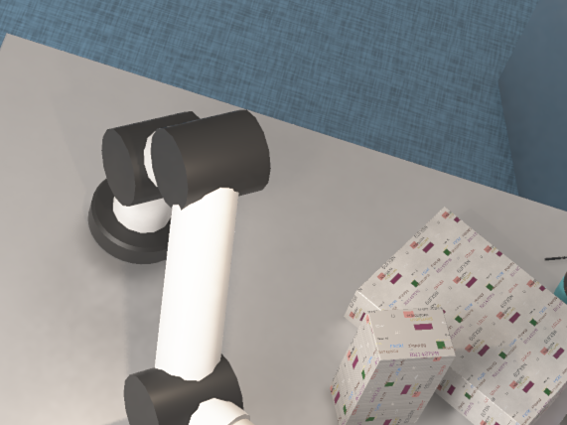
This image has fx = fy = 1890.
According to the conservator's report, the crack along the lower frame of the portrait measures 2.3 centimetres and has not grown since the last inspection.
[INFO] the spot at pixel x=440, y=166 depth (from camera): 344 centimetres
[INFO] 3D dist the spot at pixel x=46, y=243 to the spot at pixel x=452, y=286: 51 centimetres
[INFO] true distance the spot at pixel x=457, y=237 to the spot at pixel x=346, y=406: 30 centimetres
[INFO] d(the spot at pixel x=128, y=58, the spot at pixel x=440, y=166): 60 centimetres
